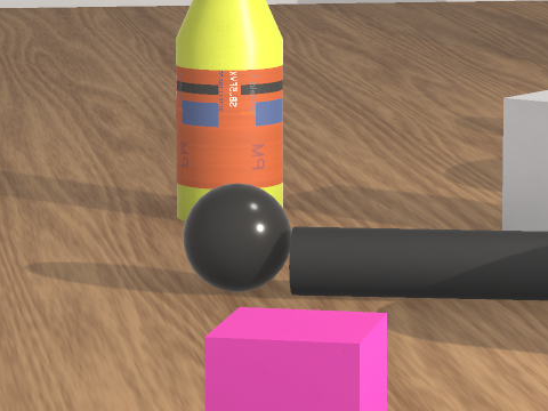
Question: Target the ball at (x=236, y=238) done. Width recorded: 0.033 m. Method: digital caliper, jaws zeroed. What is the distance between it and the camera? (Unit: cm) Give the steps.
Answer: True span: about 3.3 cm (from the question)
Edge pixels: (184, 238), (290, 238)
Span in pixels = 290 - 184 = 106 px
Focal length: about 2890 px
Depth = focal length * true span / span in pixels = 2890 * 3.3 / 106 = 90.0 cm
